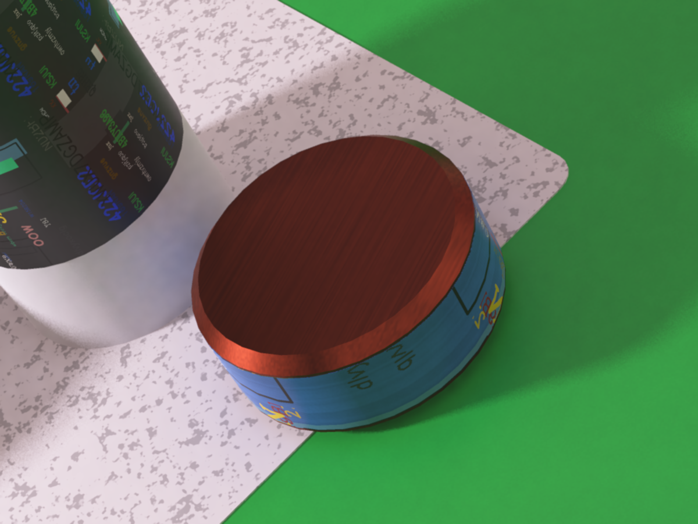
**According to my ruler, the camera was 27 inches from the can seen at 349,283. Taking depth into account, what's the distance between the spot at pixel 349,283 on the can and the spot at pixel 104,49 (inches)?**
4.7

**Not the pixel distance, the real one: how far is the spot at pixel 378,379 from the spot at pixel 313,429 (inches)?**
1.5

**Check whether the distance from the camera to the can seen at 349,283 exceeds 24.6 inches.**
yep

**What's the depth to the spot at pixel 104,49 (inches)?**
27.9

